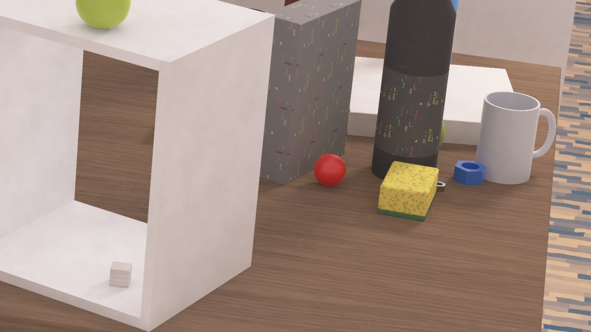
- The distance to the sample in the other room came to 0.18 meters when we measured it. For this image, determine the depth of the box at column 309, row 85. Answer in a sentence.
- The box at column 309, row 85 is at a depth of 2.7 meters.
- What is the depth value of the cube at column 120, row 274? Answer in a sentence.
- The cube at column 120, row 274 is at a depth of 2.3 meters.
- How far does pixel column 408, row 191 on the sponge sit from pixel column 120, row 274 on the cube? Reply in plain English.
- Straight-line distance, pixel column 120, row 274 on the cube to pixel column 408, row 191 on the sponge: 0.5 meters.
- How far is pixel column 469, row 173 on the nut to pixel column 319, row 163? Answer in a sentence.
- From pixel column 469, row 173 on the nut to pixel column 319, row 163 it is 0.2 meters.
